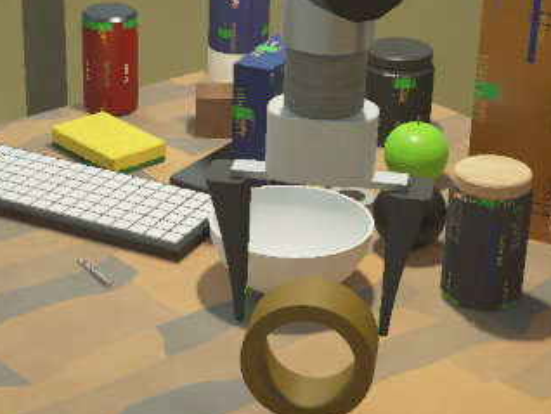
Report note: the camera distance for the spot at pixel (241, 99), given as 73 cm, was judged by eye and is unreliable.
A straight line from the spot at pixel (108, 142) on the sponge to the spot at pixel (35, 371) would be 43.7 cm long.
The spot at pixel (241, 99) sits 145.1 cm from the camera.
